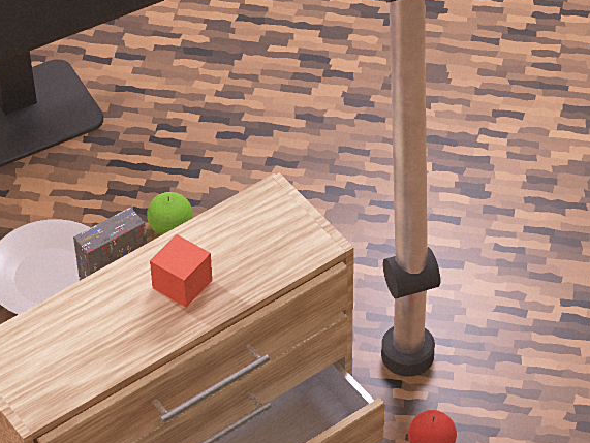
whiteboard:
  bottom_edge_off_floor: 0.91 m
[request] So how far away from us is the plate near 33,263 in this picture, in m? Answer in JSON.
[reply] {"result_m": 3.23}
